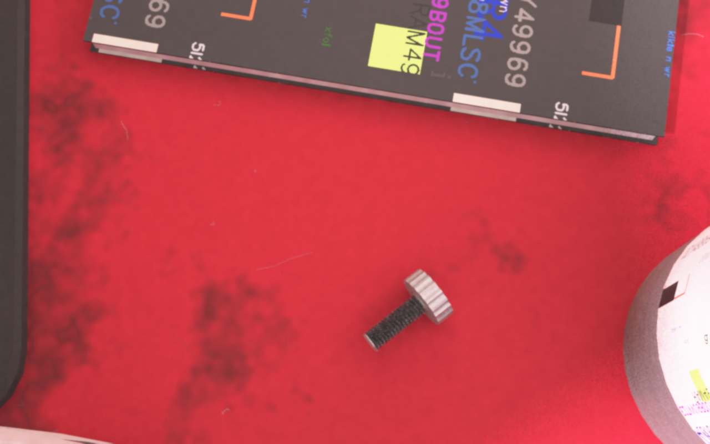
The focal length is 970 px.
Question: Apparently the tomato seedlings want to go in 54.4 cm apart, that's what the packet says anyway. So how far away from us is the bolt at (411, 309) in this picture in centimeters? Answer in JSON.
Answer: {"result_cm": 32.9}

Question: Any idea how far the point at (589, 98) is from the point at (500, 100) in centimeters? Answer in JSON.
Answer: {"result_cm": 3.2}

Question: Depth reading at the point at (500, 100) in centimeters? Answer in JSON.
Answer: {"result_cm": 35}

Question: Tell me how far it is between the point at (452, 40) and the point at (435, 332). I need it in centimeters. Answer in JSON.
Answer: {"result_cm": 10.7}

